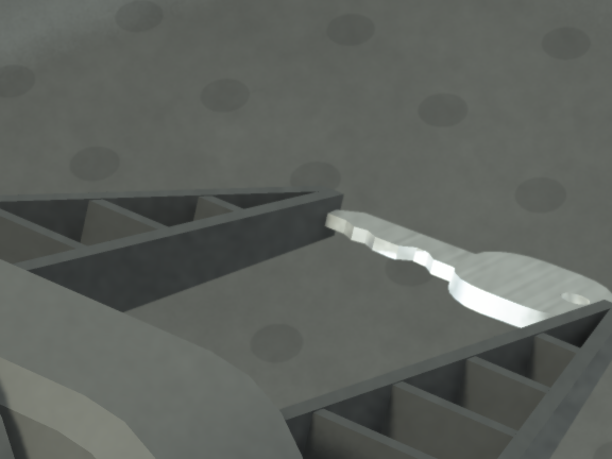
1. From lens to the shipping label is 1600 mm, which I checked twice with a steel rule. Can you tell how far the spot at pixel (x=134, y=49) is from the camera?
Roughly 888 mm.
